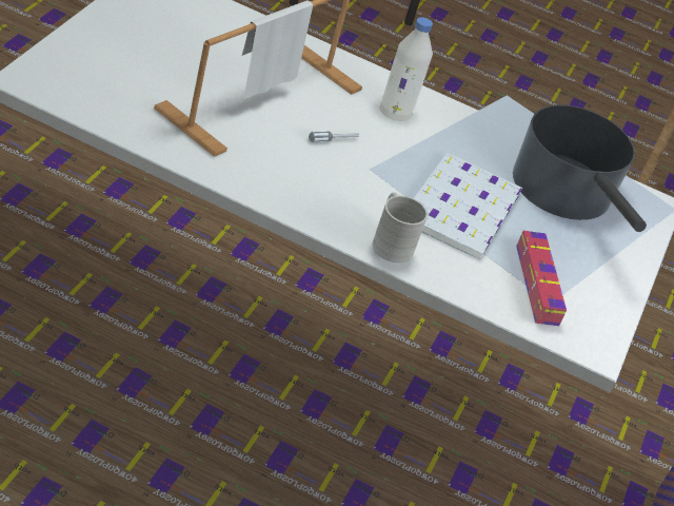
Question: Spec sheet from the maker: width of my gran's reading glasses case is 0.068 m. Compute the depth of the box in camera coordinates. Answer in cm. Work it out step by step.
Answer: Real size ≈ 5.3 cm
Edges: (526, 282), (556, 274)
Size in pixels = sqrt((556 - 526)^2 + (282 - 274)^2) = 31 px
Focal length ≈ 1320 px
Depth = focal length * real size / size in pixels = 1320 * 5.3 / 31 = 225.7 cm
